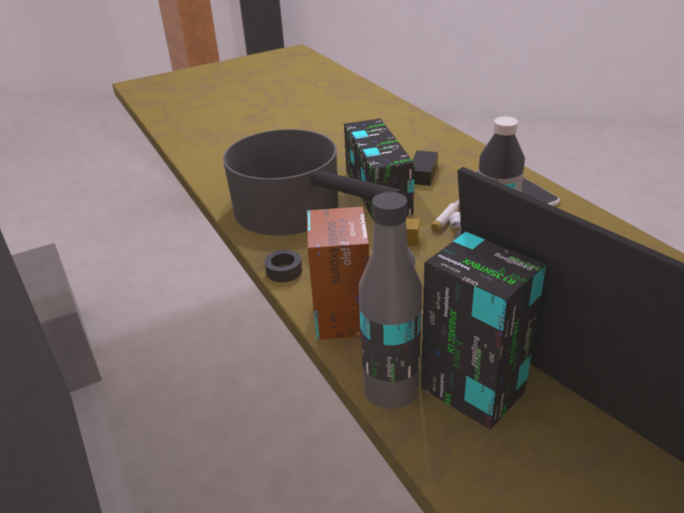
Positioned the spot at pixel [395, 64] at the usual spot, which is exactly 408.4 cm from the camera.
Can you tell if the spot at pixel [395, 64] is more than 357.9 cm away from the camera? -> yes
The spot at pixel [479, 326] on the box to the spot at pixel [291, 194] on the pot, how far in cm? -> 48.8 cm
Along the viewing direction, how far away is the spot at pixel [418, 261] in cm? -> 103.4 cm
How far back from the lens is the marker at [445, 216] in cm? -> 111.3 cm
